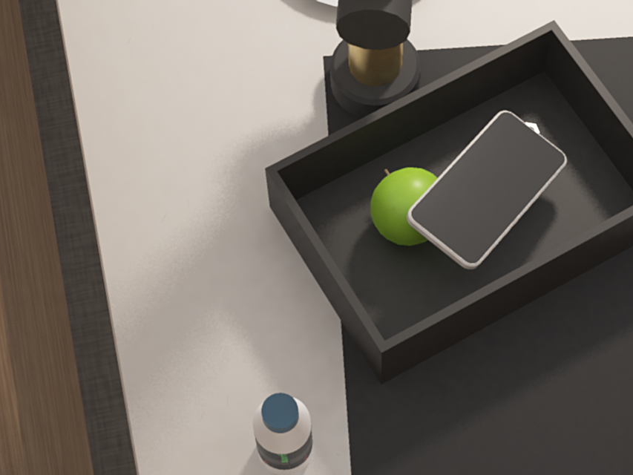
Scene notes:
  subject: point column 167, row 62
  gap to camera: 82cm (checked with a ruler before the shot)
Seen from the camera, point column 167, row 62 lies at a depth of 82cm.
